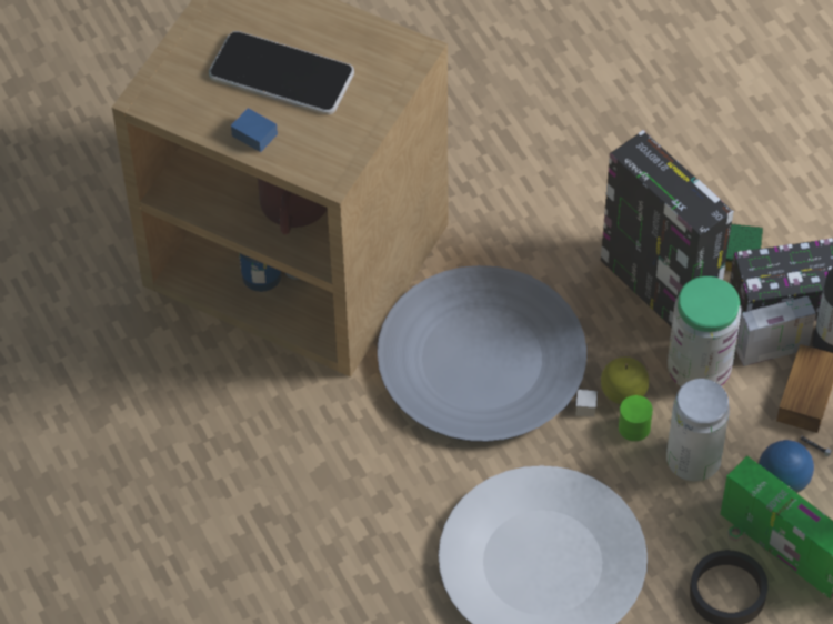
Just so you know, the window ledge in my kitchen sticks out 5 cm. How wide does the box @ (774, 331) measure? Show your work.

Depth ≈ 324.1 cm
Edges: (737, 341), (813, 321)
Span in pixels = √((813 − 737)² + (341 − 321)²) = 79 px
Focal length ≈ 2610 px
Physical span = depth × span in pixels / focal length = 324.1 × 79 / 2610 = 9.8 cm
